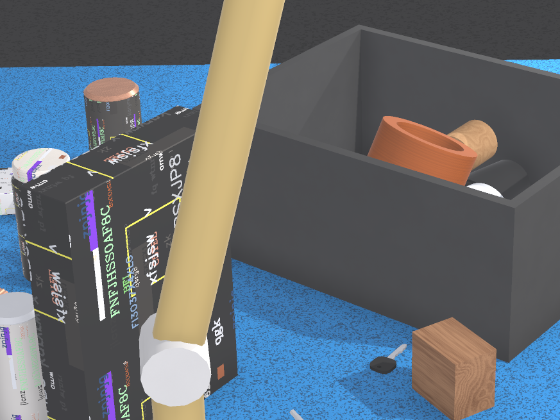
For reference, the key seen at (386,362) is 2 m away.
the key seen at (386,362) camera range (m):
2
